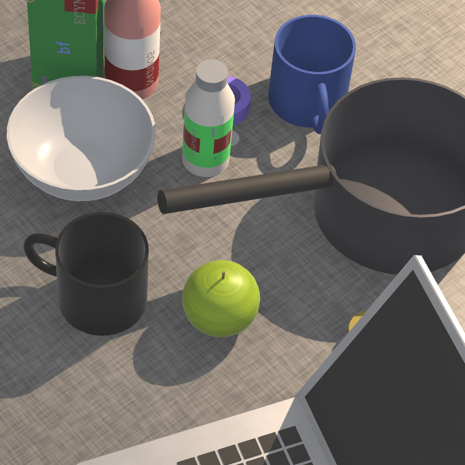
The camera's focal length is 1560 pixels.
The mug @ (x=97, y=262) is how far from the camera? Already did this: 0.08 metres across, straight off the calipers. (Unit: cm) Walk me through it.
Real size = 8.0 cm (as stated)
Endpoints: (57, 289), (148, 256)
Size in the image = sqrt((148 - 57)^2 + (289 - 256)^2) = 97 px
Depth = focal length * real size / size in the image = 1560 * 8.0 / 97 = 128.7 cm
